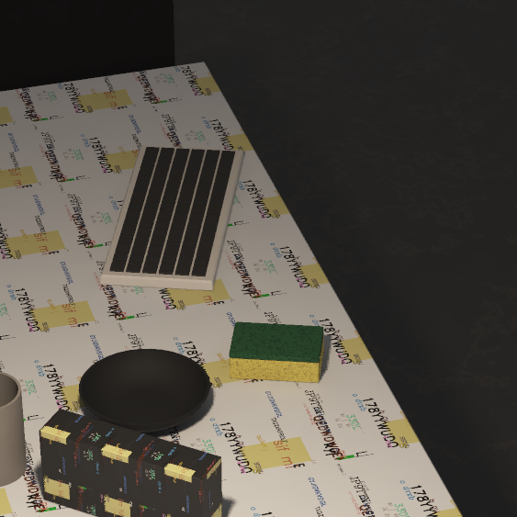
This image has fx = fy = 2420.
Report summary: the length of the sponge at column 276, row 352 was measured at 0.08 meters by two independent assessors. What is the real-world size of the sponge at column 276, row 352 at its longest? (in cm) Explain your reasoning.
True size = 8.0 cm, as given
No estimate is needed, so the answer is 8.0 cm.
